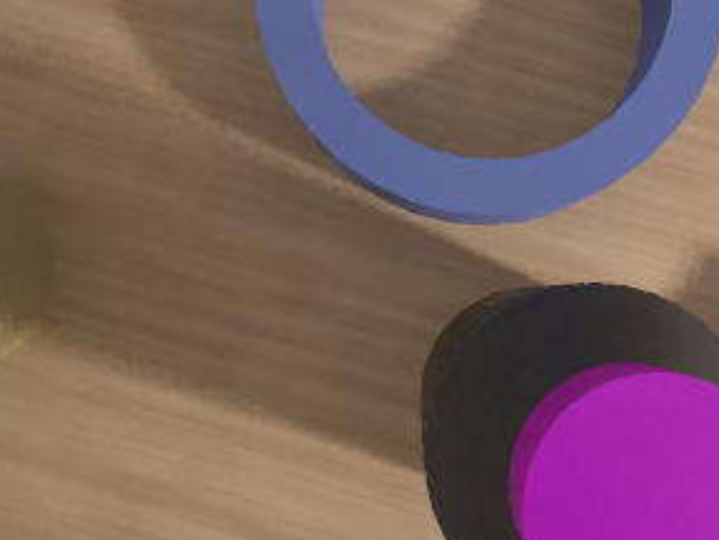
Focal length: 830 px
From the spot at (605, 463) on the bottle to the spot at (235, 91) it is 13.9cm.
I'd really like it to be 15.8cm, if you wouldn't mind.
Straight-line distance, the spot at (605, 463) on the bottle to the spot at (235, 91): 13.9cm.
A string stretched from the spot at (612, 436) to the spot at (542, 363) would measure 2cm.
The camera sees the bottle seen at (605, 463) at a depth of 8.9cm.
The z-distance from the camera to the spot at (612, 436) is 8.9cm.
